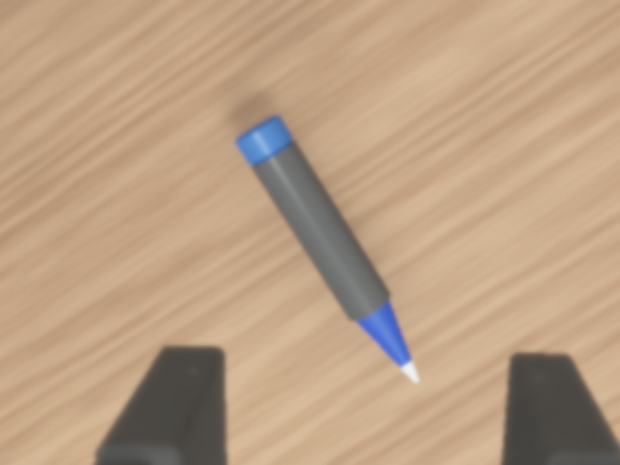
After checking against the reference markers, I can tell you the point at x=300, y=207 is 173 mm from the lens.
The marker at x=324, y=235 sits 175 mm from the camera.
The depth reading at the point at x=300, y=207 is 173 mm.
